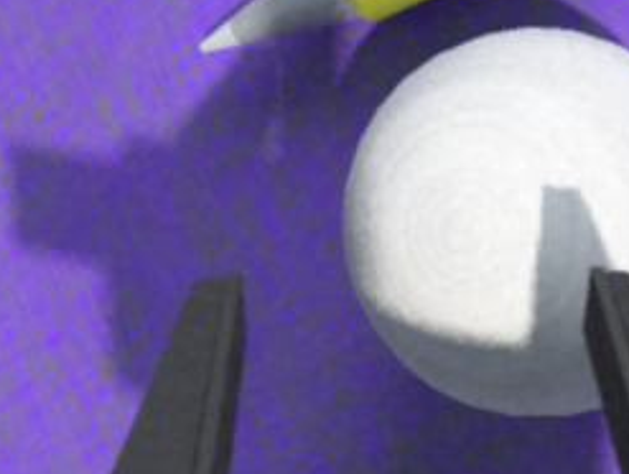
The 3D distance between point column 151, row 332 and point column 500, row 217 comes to 0.117 meters.
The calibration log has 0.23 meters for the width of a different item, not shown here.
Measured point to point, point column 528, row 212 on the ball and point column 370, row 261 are 0.025 meters apart.
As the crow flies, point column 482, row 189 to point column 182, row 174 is 0.105 meters.
